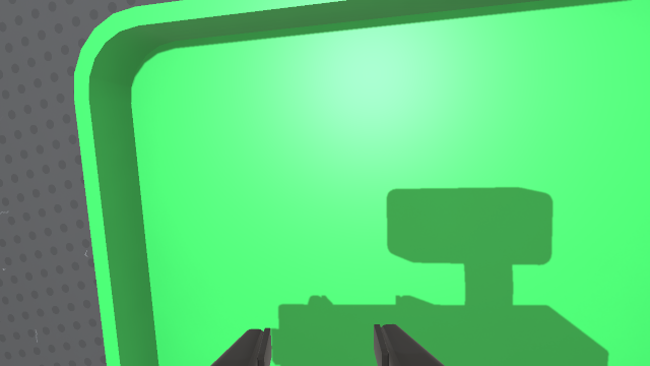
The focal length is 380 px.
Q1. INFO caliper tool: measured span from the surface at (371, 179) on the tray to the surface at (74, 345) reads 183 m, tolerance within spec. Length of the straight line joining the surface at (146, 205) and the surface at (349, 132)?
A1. Approximately 103 millimeters.

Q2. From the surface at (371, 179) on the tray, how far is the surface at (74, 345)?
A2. It looks closer to 183 millimeters, so I'd double-check that 183 m.

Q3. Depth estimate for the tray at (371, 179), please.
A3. 160 millimeters, roughly.

